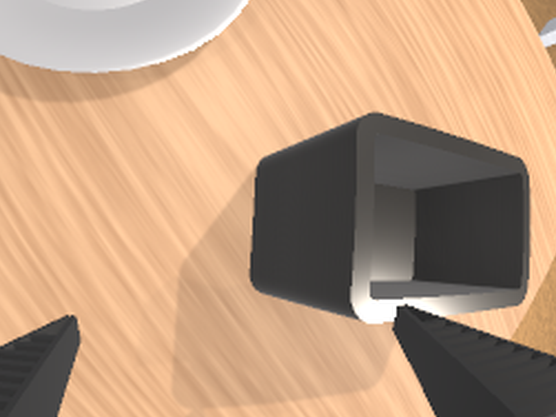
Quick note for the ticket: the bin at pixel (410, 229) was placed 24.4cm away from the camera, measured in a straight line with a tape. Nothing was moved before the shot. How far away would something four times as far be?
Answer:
97.6cm
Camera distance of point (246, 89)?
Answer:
20.3cm
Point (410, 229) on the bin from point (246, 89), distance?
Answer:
12.7cm
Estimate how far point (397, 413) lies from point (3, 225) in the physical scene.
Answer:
24.9cm
